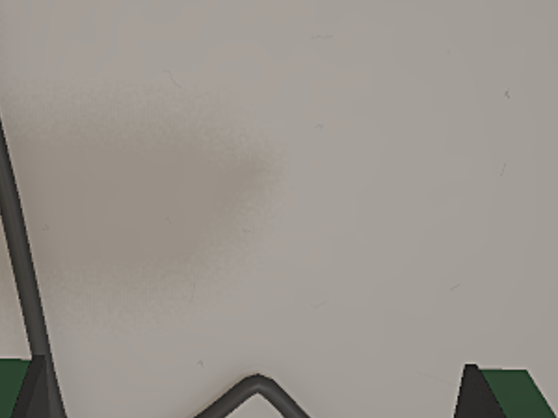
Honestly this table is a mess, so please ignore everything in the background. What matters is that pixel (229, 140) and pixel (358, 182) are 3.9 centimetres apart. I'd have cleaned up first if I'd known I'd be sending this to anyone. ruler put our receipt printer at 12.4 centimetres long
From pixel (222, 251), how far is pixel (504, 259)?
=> 8.5 centimetres.
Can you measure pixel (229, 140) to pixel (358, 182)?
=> 3.9 centimetres.
